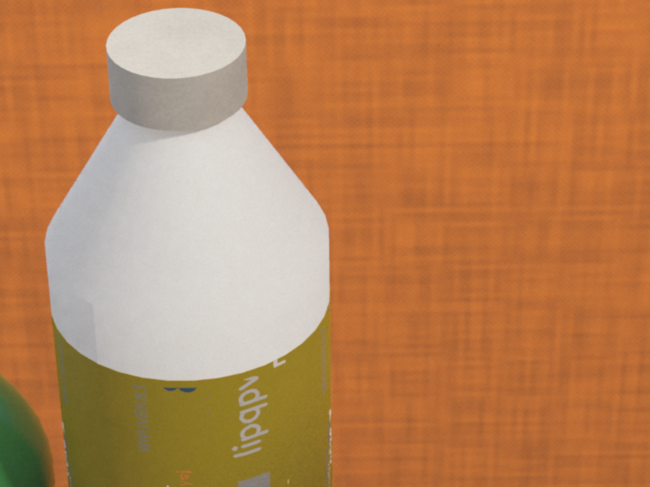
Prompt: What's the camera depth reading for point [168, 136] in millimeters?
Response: 496 millimeters

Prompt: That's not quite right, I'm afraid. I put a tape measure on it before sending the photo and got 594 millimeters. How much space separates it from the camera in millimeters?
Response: 594 millimeters

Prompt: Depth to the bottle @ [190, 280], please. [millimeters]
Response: 598 millimeters

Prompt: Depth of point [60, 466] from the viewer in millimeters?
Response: 1174 millimeters

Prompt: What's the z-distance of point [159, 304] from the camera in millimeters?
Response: 599 millimeters

